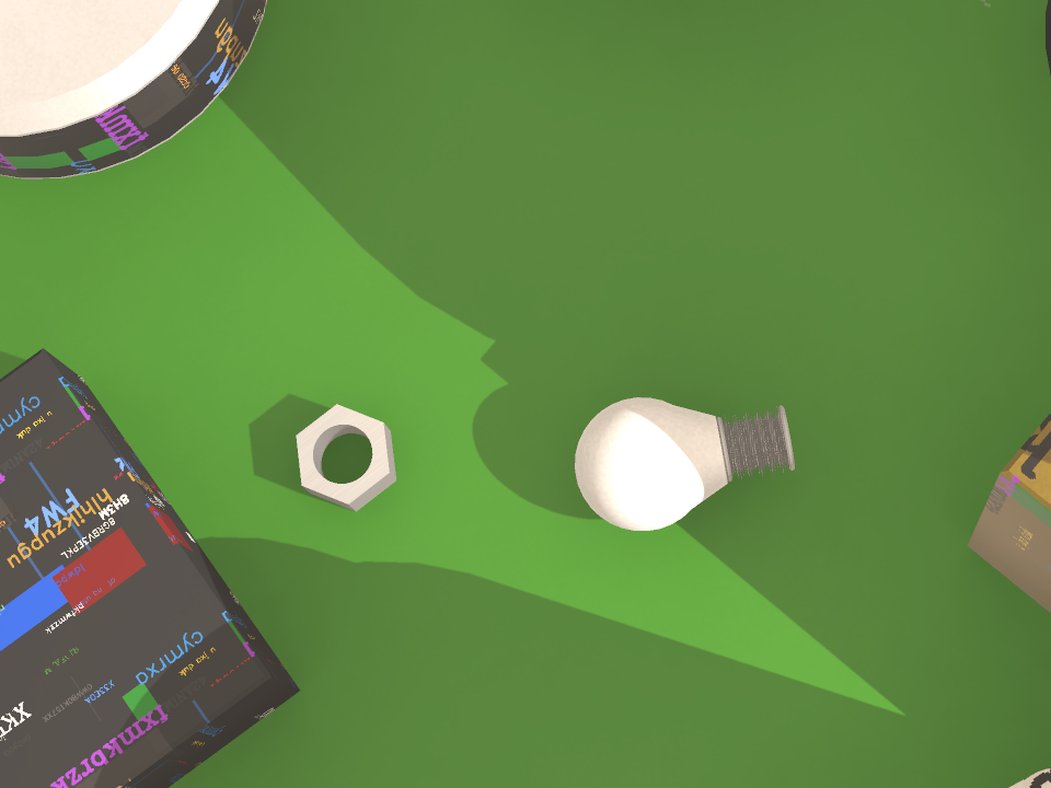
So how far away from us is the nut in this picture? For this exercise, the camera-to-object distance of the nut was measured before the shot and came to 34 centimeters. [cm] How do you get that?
Distance from the camera = 34.0 cm (given)
There's nothing to calculate: the depth is 34.0 cm.
